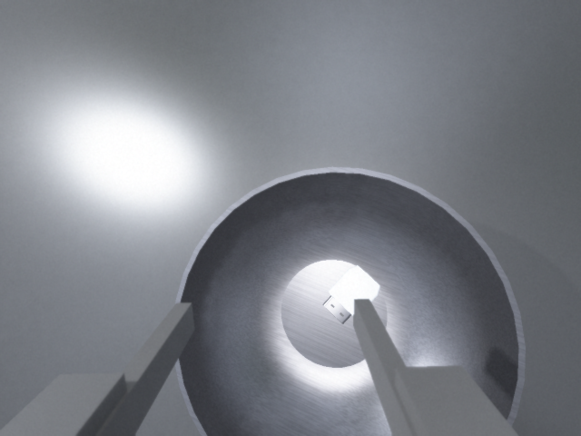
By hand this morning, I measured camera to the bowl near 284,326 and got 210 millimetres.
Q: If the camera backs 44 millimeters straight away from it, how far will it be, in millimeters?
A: 254
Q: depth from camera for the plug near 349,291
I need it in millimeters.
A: 198
